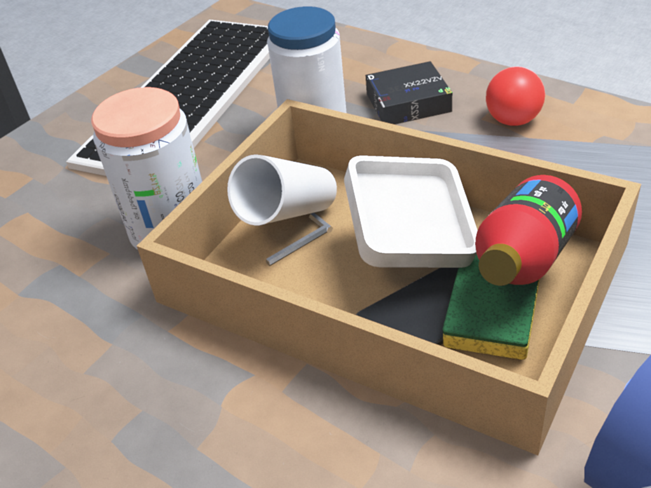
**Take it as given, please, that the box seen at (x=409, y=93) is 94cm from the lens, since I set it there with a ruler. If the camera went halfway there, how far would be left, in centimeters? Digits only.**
47

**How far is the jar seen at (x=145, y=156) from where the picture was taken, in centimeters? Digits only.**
72.2

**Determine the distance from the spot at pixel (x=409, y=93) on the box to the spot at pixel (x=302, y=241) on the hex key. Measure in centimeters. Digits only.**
26.1

